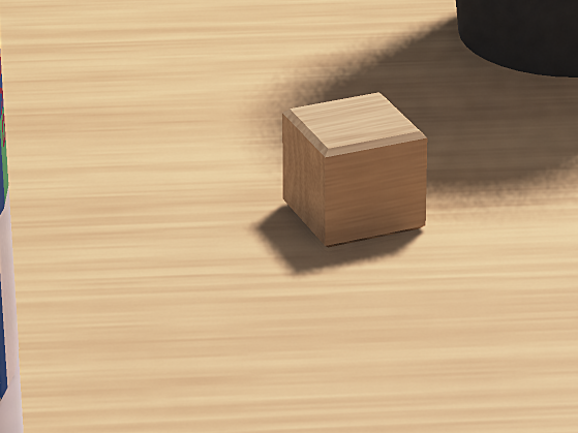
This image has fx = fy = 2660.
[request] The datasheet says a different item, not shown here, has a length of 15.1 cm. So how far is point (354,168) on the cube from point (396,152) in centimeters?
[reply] 0.9
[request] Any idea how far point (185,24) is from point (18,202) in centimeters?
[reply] 9.5
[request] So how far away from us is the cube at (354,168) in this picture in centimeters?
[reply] 51.8
